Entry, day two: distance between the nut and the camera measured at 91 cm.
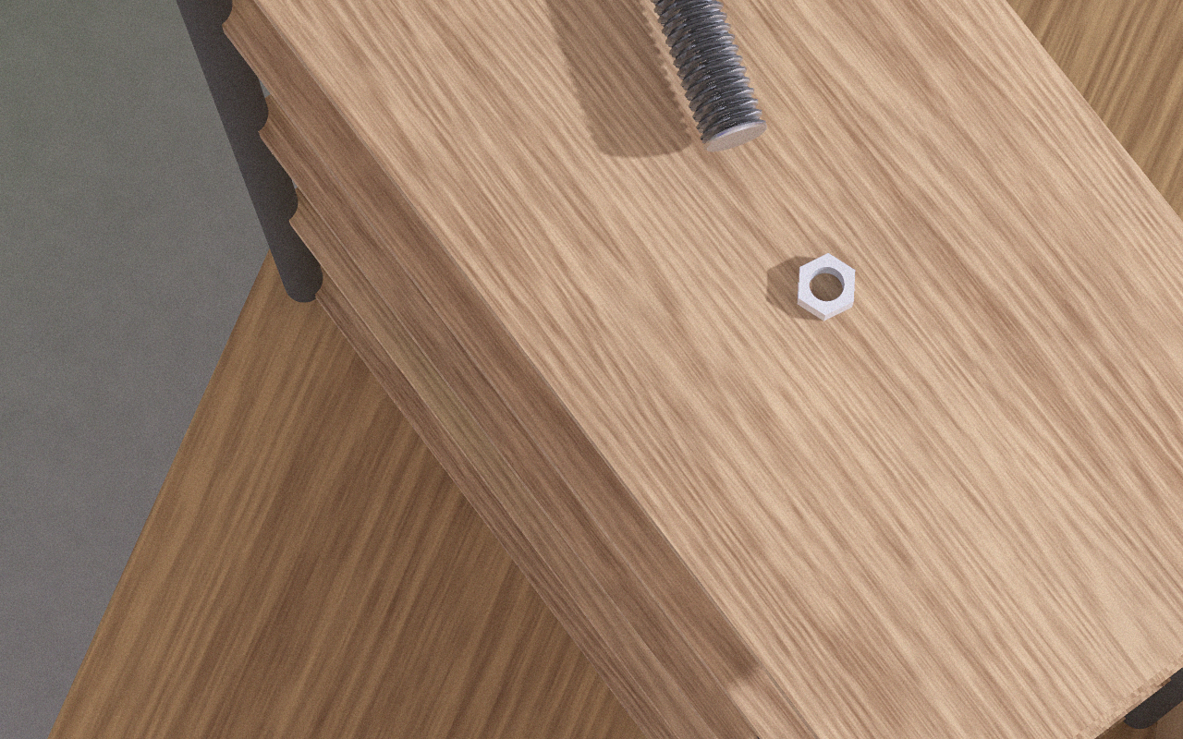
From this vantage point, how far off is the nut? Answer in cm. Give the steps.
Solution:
Distance from the camera = 91.0 cm (as stated)
So the depth is 91.0 cm.
